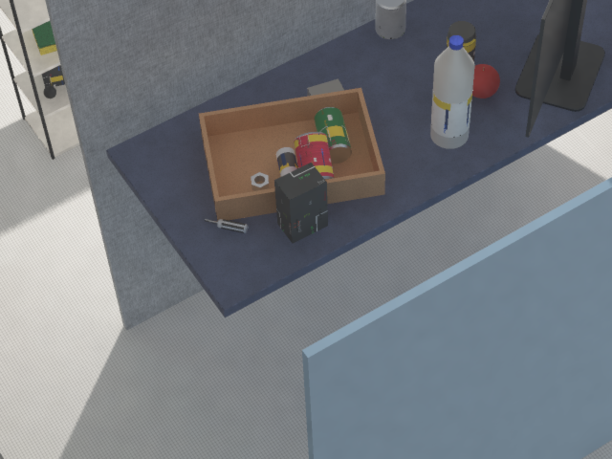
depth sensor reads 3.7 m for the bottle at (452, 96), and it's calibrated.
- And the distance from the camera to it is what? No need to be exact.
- 3.7 m
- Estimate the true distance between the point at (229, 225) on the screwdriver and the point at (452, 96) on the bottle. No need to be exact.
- Approx. 0.6 m
